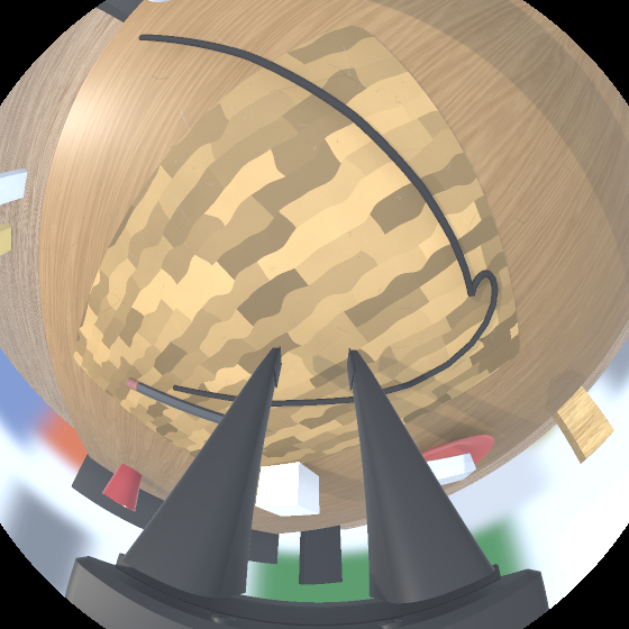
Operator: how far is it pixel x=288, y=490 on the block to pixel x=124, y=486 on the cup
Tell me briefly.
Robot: About 40.8 cm apart.
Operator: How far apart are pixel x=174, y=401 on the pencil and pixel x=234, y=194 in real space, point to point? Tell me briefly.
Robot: Close to 16.2 cm.
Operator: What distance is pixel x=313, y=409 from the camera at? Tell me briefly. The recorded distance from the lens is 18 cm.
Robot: Depth: 18 cm.
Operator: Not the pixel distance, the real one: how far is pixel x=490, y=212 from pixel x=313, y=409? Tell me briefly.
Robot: It comes to 18.9 cm.
